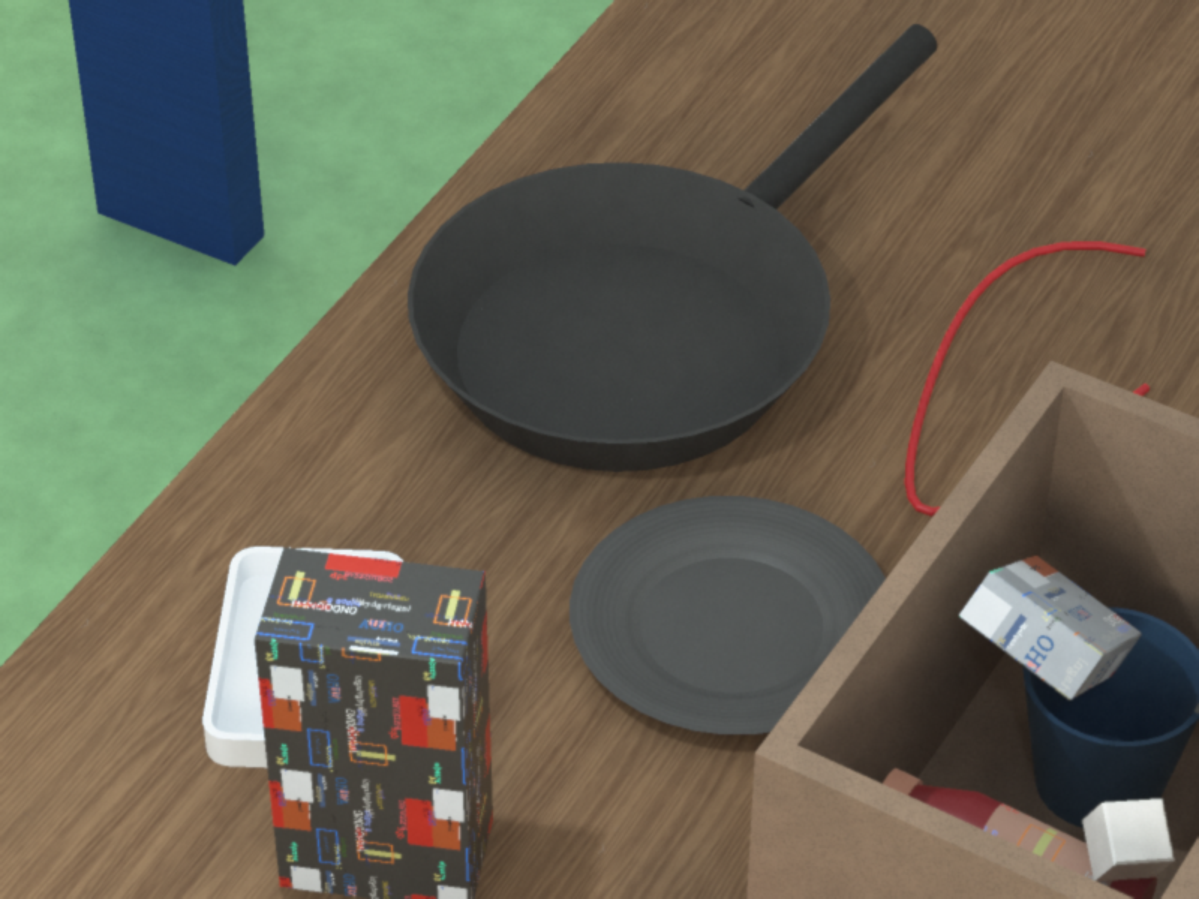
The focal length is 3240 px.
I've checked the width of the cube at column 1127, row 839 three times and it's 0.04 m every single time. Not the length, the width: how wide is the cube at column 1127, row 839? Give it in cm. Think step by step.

Physical size ≈ 4.0 cm (your figure)
No estimate is needed, so the answer is 4.0 cm.
